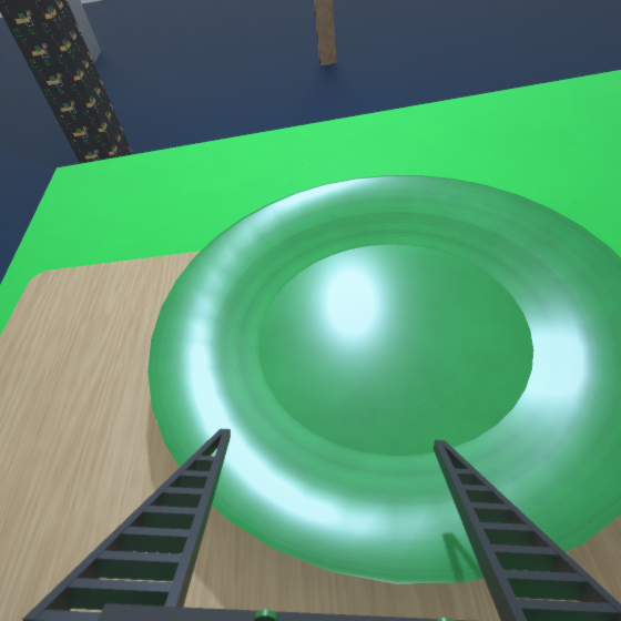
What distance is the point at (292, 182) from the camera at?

372 mm.

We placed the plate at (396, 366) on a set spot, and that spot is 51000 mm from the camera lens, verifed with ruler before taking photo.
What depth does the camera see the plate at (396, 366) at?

51000 mm can't be right. It looks like about 233 mm.

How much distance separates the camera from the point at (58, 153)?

1929 mm.

